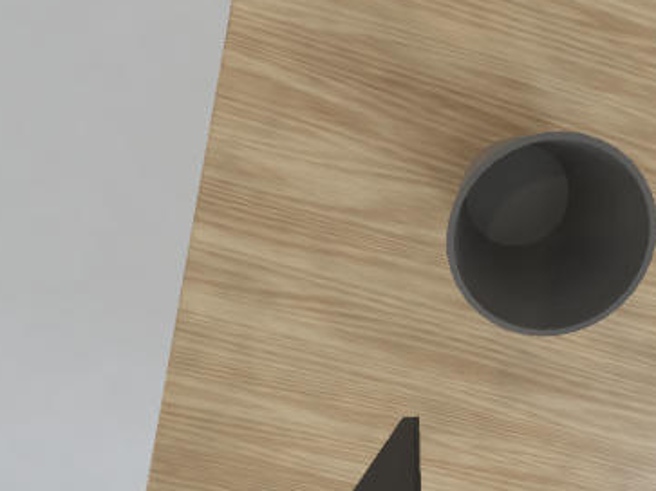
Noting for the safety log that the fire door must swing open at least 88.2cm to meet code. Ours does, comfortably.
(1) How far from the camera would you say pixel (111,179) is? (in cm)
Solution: It's roughly 126 cm from the lens.
